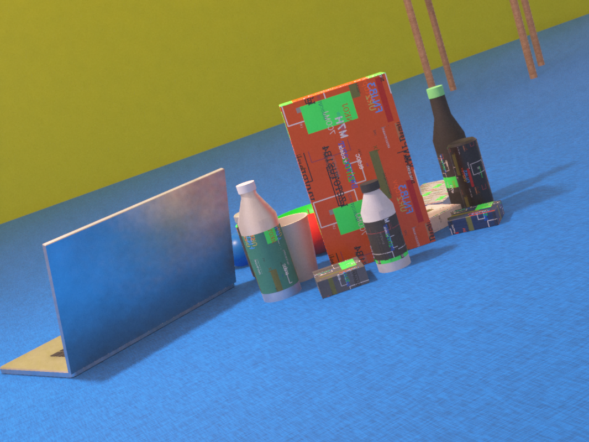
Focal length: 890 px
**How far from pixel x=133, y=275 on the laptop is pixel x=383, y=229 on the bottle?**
0.4 meters

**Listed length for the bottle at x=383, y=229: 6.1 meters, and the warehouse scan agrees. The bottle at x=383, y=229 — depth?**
1.38 meters

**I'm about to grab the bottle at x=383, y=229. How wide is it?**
0.05 meters

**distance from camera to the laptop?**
1.42 meters

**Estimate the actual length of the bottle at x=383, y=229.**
It looks closer to 0.15 meters, so I'd double-check that 6.1 meters.

